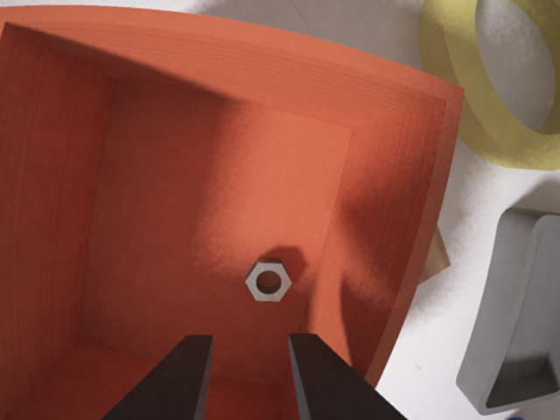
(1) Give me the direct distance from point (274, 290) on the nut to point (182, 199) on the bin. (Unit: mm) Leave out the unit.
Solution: 53
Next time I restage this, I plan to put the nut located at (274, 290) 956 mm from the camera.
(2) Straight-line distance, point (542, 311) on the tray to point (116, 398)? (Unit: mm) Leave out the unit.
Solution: 224
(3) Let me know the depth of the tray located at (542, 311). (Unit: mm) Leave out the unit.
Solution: 159
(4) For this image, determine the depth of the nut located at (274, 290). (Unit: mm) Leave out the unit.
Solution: 141
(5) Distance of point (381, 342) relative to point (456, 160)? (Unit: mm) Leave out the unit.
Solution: 109
